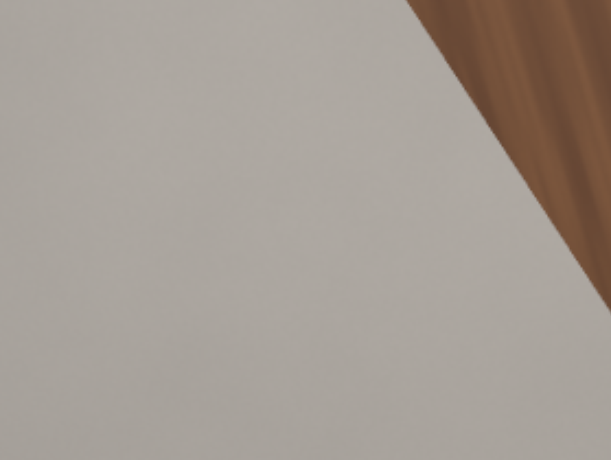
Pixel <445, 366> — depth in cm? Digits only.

11.8

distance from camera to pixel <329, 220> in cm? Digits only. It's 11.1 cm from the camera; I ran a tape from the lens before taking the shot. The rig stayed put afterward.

11.1

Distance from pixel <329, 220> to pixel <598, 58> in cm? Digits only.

3.7

